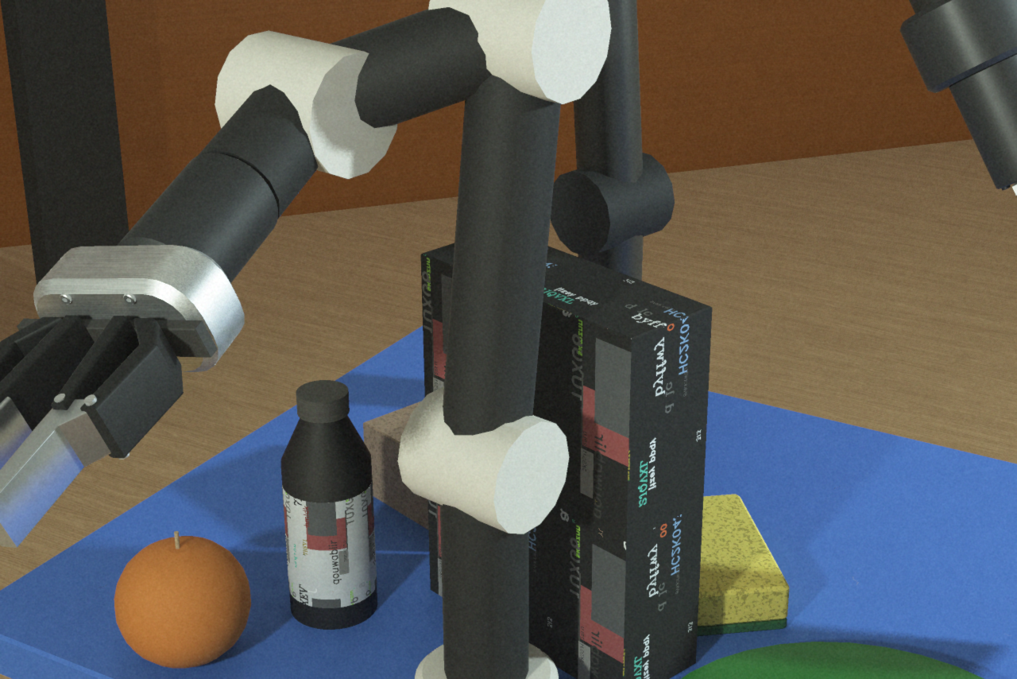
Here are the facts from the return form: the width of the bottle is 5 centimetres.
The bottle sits 94 centimetres from the camera.
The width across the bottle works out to 5 centimetres.
